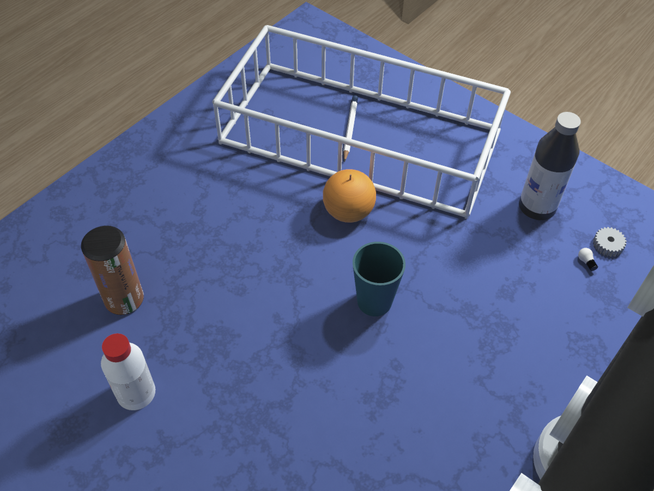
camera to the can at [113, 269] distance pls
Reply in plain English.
Seen from the camera, the can at [113, 269] lies at a depth of 94.4 cm.
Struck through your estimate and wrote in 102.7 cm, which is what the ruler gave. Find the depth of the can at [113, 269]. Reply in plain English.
The scene depth at the can at [113, 269] is 102.7 cm.
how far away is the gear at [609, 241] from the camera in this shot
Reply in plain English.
The distance from the camera to the gear at [609, 241] is 119 cm.
